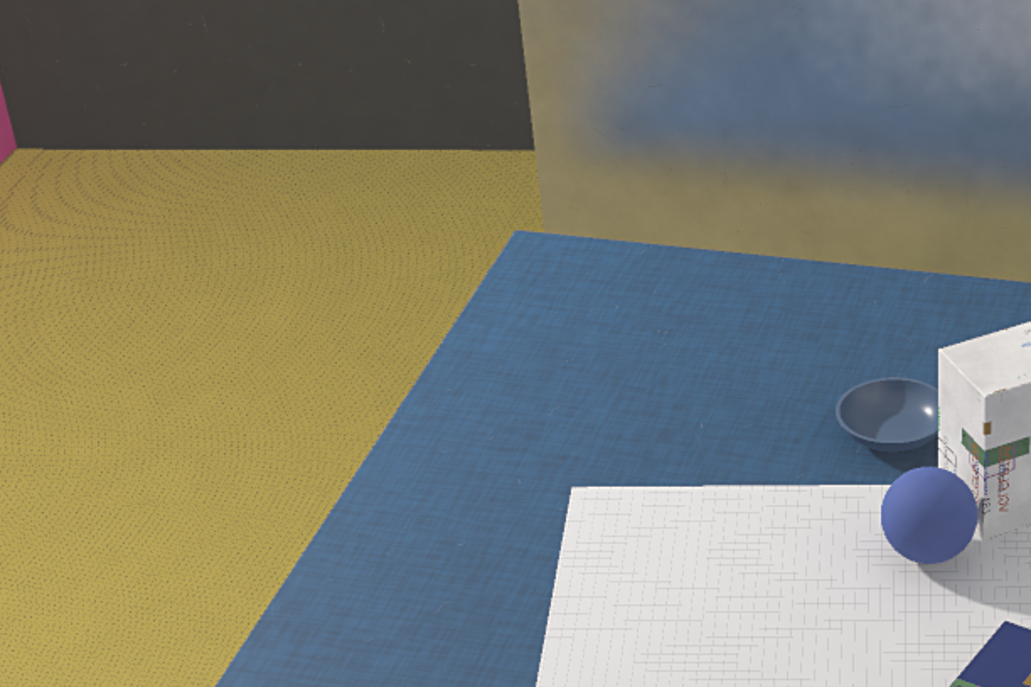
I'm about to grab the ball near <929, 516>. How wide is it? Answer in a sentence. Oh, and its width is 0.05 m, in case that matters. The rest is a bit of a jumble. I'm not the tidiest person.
The physical width of the ball near <929, 516> comes out to 0.05 m.
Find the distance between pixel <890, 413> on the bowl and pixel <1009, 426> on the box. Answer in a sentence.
As the crow flies, pixel <890, 413> on the bowl to pixel <1009, 426> on the box is 0.15 m.
